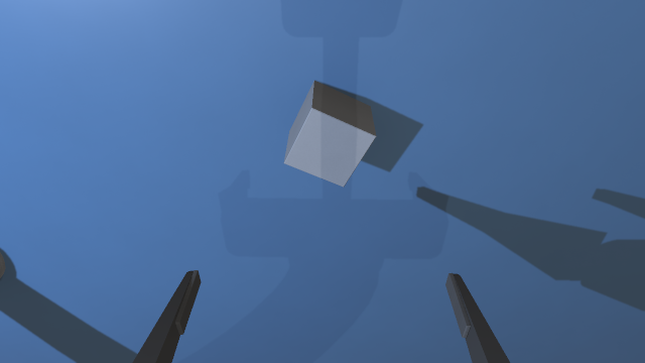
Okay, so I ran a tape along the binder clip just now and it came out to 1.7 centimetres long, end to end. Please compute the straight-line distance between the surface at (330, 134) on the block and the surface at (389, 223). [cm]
11.8 centimetres

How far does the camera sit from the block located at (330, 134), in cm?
21.3 centimetres

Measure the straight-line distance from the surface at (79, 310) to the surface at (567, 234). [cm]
44.3 centimetres

